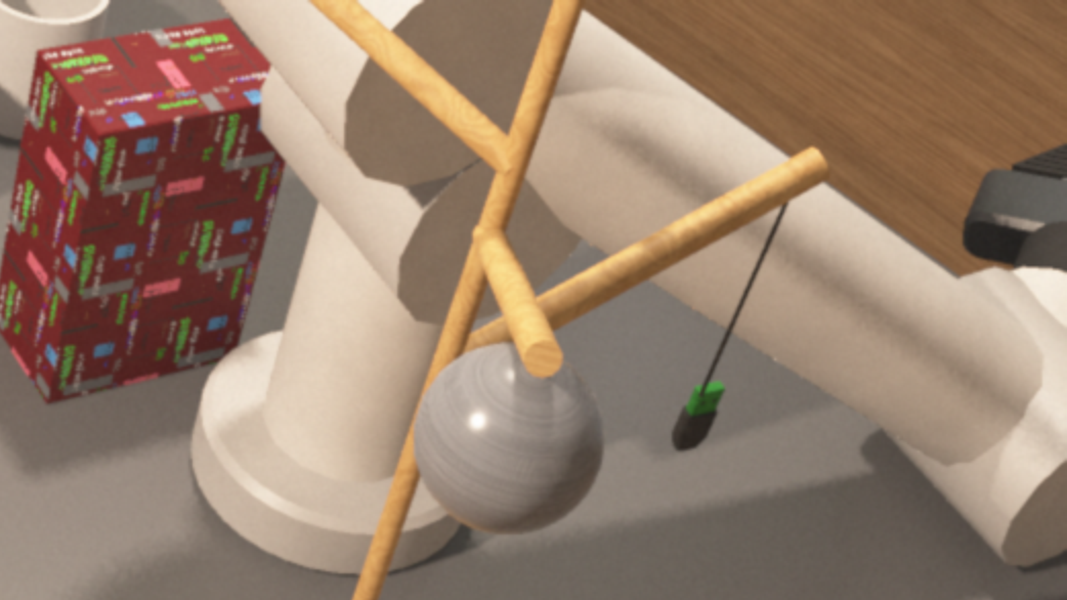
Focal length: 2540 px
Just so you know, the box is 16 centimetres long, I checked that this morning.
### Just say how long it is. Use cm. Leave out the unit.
16

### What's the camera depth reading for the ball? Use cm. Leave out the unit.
65.9

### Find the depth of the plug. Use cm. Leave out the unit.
89

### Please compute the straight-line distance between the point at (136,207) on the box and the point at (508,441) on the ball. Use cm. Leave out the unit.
40.1

